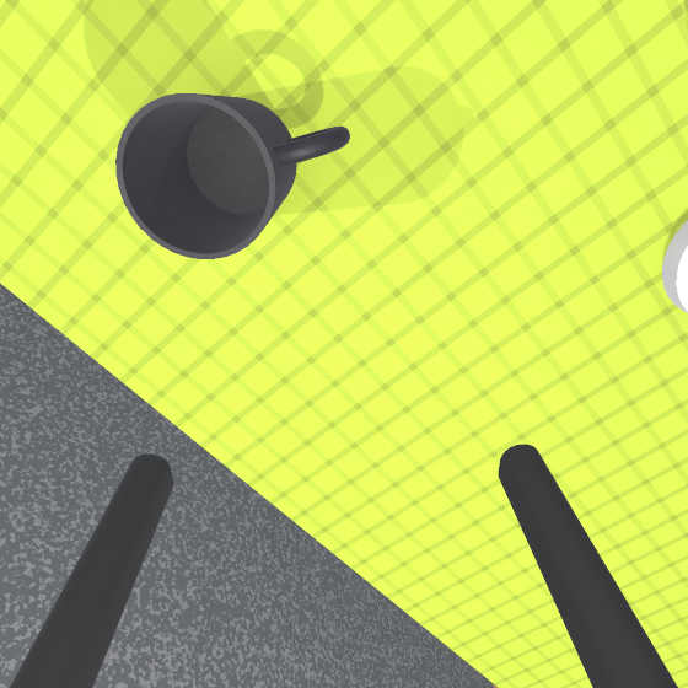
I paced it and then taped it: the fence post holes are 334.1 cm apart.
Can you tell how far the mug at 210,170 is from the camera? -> Measured from the camera, the mug at 210,170 is 31.4 cm away.
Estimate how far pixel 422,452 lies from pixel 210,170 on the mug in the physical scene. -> The straight-line distance between pixel 210,170 on the mug and pixel 422,452 is 27.8 cm.
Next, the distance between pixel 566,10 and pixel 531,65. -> The 3D distance between pixel 566,10 and pixel 531,65 comes to 3.2 cm.
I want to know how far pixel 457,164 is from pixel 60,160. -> Measured in 3D, the distance from pixel 457,164 to pixel 60,160 is 25.9 cm.
